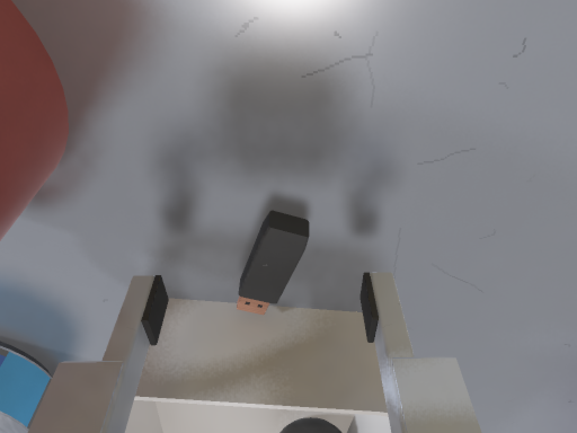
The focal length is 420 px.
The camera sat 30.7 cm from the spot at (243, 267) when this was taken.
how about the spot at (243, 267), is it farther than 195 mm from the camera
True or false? True
